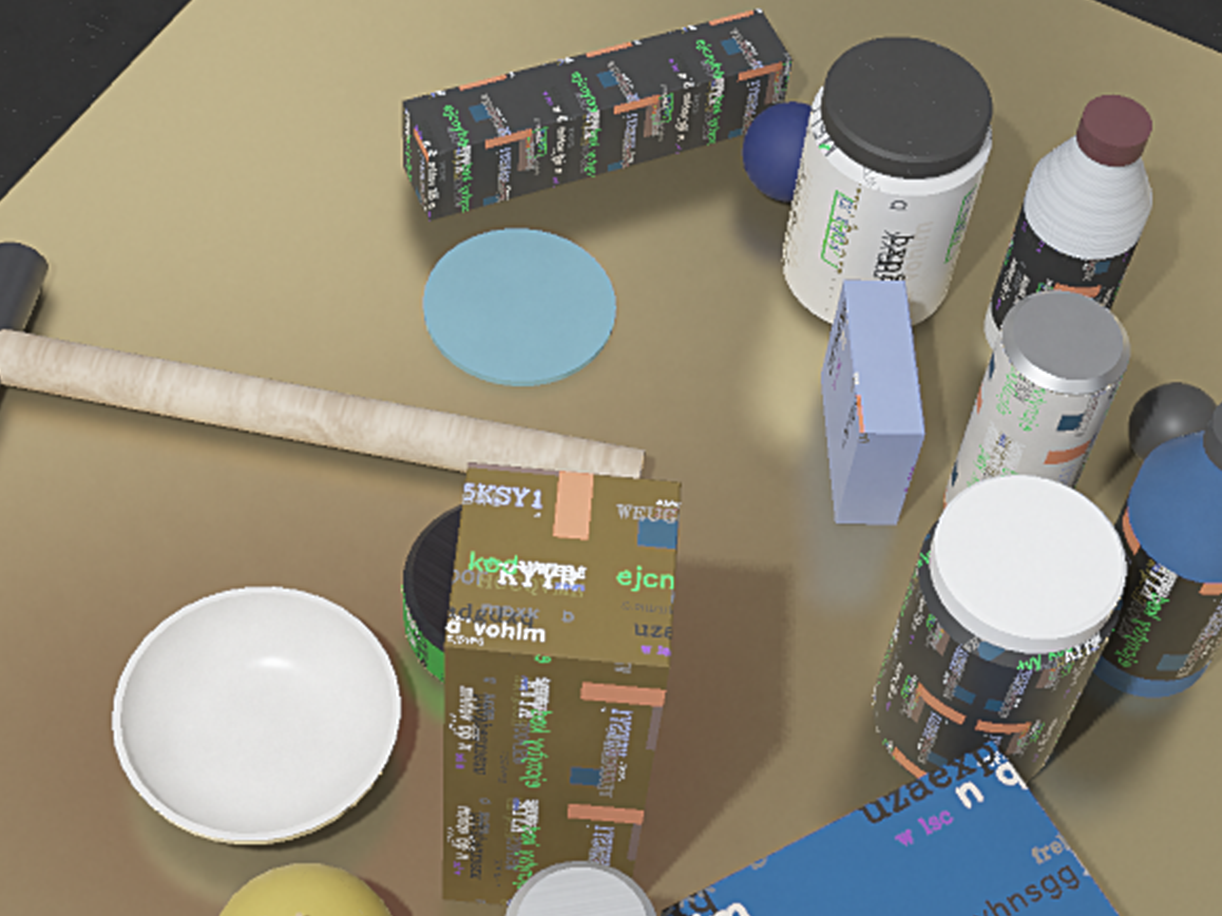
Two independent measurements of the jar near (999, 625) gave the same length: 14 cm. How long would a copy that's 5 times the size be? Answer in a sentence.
That would be 70 cm.
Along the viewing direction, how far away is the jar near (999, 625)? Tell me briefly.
99 cm.
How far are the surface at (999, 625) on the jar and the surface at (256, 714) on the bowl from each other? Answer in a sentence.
I get 37 cm.
